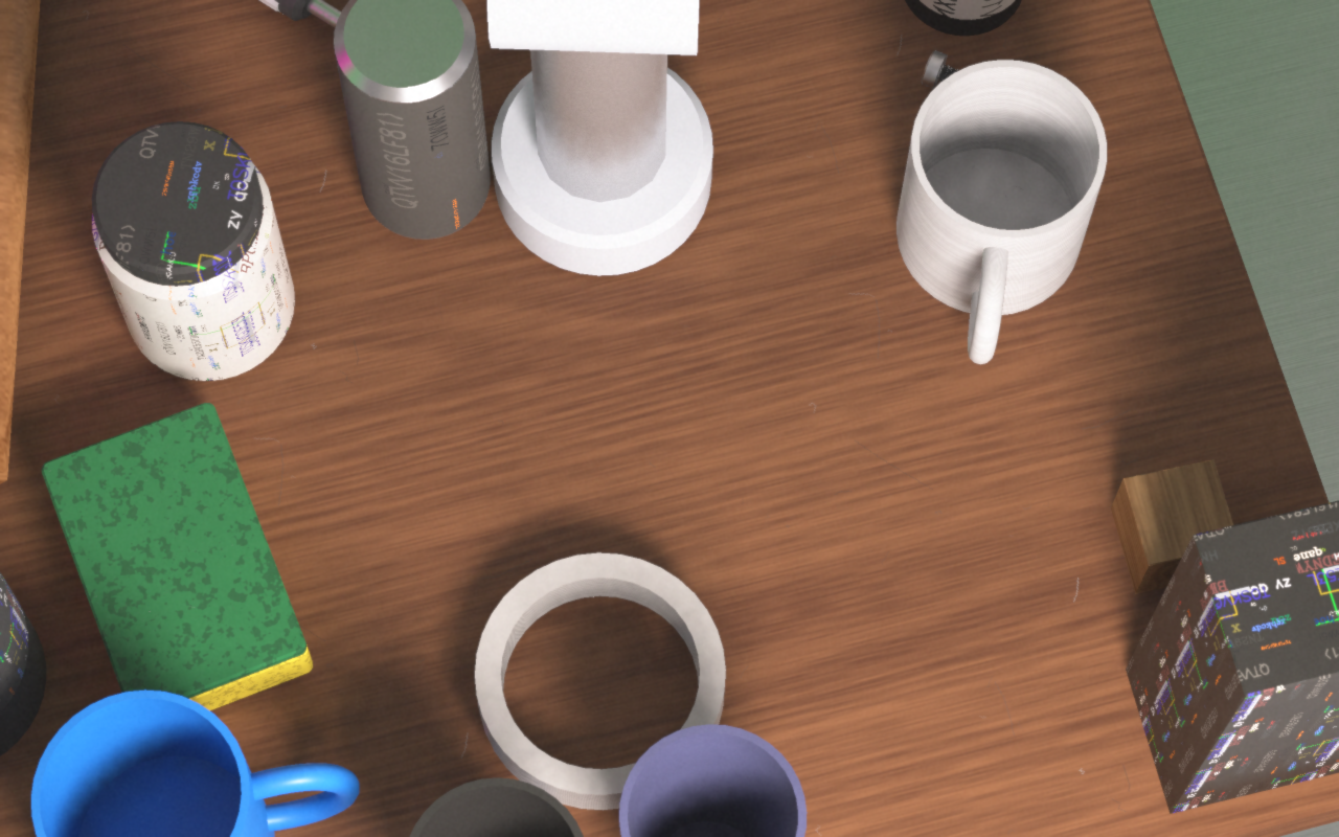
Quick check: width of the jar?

Somewhere near 6.6 cm.

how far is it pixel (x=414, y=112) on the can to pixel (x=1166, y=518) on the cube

Estimated: 32.7 cm.

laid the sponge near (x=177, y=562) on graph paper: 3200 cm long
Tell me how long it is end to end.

Roughly 11.3 cm. The 3200 cm figure must have the wrong number or unit.

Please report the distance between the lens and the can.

About 120.5 cm.

